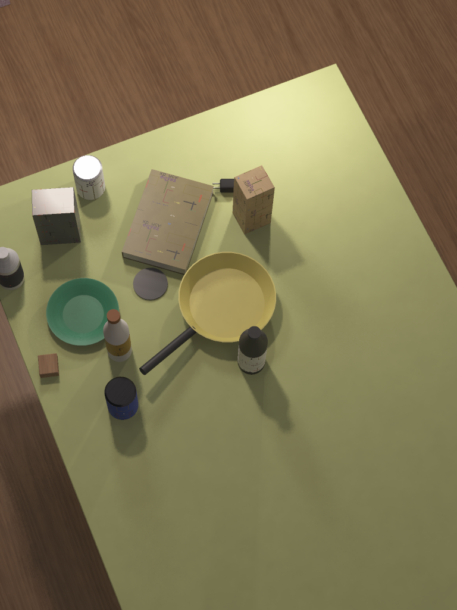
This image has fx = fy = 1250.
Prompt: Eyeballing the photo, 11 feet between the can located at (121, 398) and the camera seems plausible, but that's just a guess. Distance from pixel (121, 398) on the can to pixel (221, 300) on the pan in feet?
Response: 1.3

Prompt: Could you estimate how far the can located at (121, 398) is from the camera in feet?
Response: 9.5

